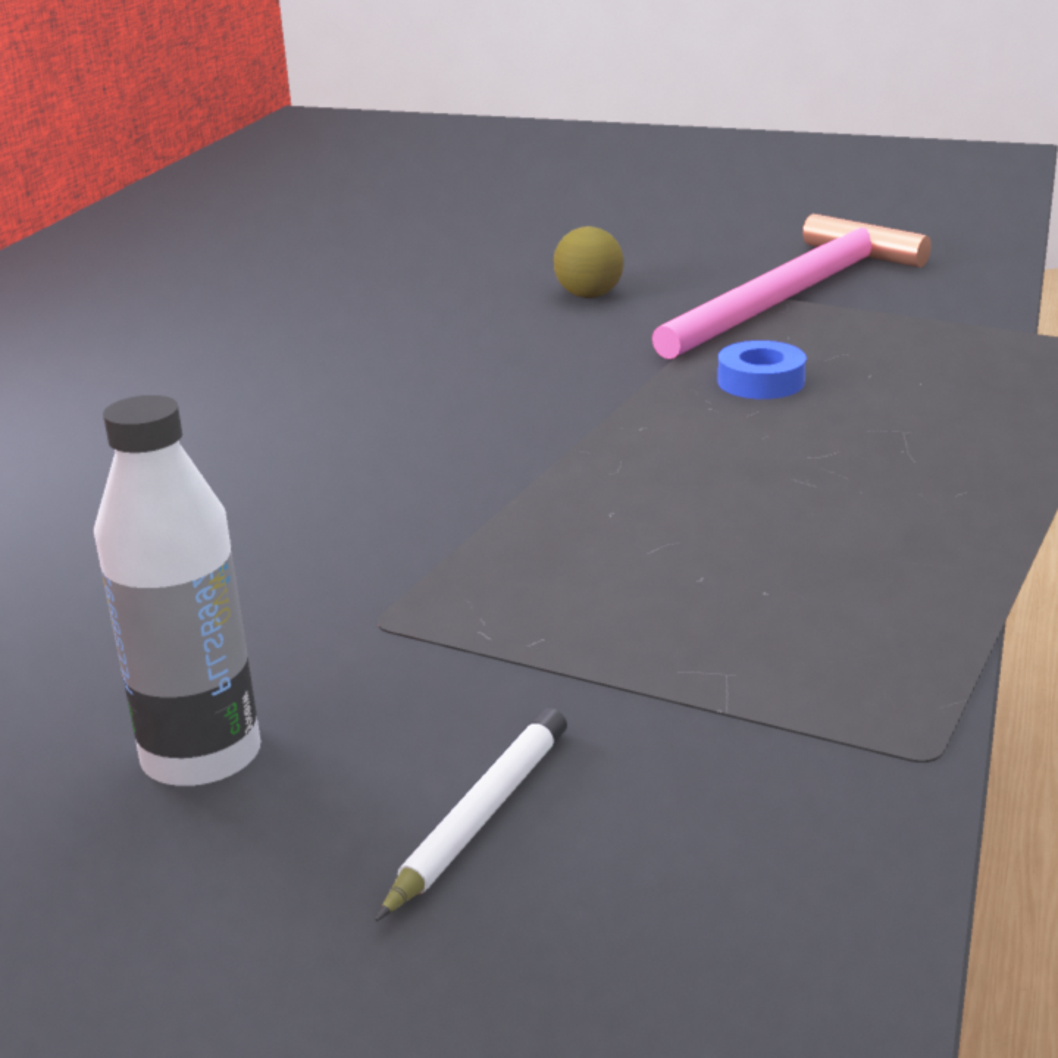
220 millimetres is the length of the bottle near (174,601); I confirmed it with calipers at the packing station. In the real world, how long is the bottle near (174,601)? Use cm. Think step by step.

Real size ≈ 22.0 cm (given)
Answer: 22.0 cm
